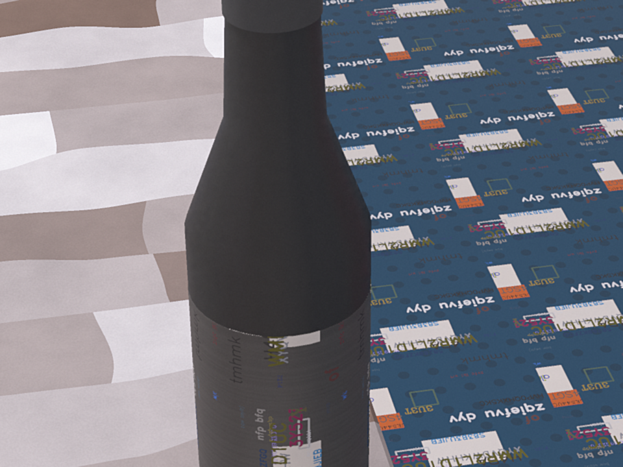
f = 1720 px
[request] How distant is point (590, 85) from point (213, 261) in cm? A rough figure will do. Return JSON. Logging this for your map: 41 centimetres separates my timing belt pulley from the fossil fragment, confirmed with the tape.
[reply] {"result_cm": 225}
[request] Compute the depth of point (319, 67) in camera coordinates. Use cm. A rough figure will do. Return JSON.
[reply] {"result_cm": 51}
